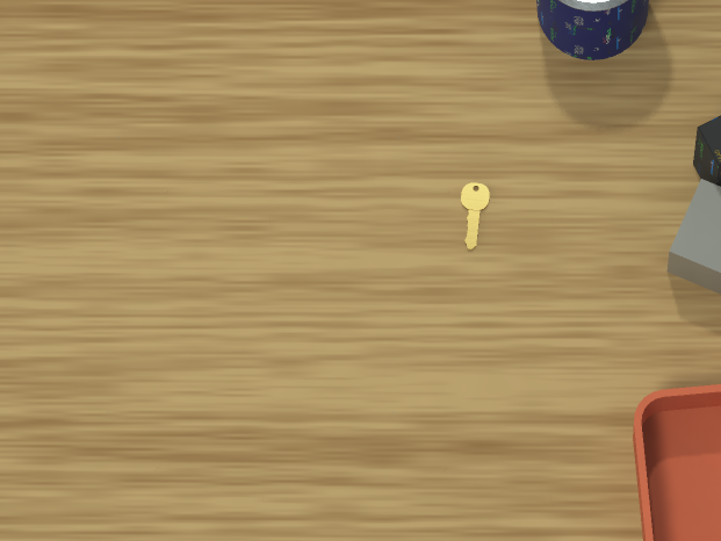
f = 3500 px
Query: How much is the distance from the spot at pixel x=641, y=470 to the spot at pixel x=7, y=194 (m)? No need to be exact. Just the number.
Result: 0.5
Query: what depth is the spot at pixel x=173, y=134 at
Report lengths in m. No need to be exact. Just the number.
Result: 2.3
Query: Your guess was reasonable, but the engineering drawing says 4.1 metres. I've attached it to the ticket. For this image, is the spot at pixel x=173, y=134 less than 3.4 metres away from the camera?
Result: no
